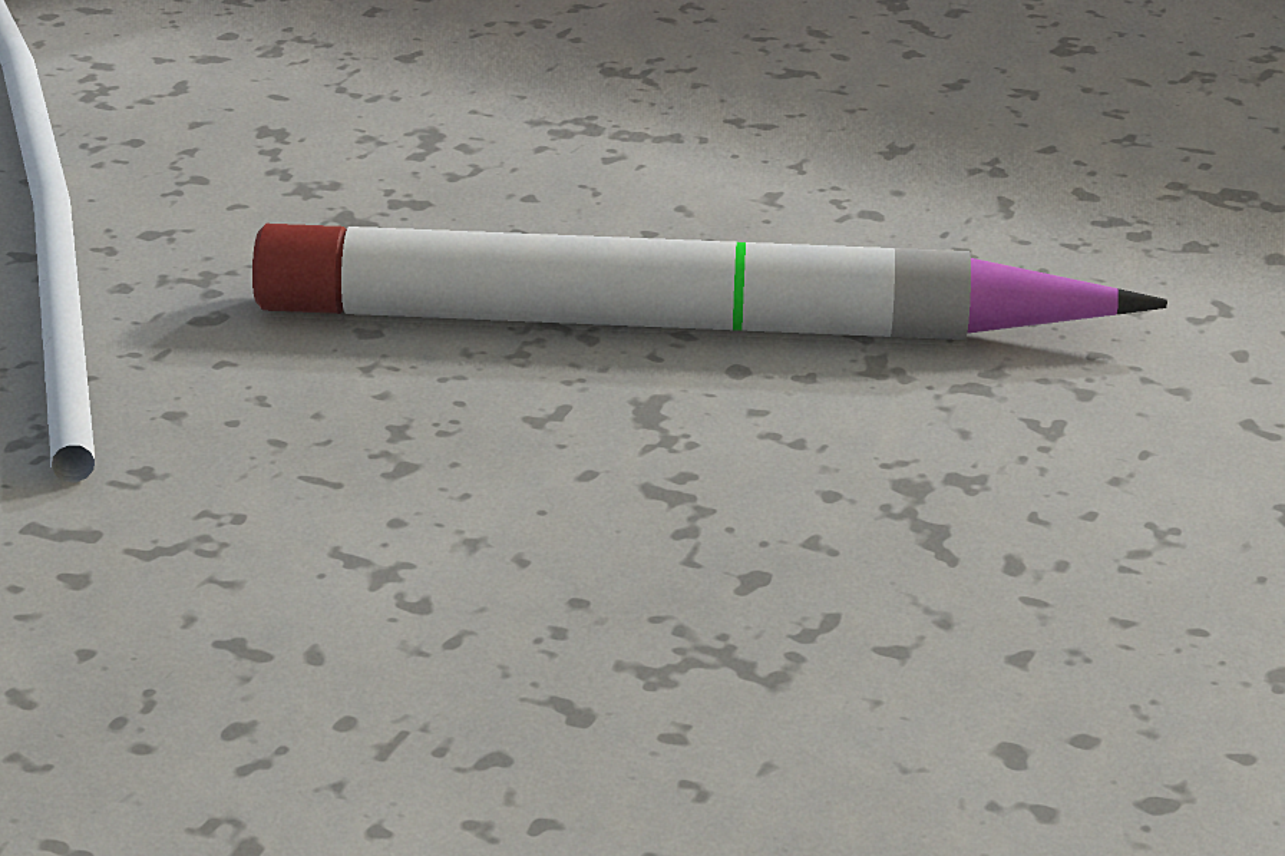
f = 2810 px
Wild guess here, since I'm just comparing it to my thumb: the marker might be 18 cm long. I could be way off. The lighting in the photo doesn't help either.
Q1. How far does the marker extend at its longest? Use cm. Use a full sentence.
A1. The span of the marker along its longest direction is 14.1 cm.

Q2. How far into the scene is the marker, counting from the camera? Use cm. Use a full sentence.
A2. The scene depth at the marker is 43.3 cm.

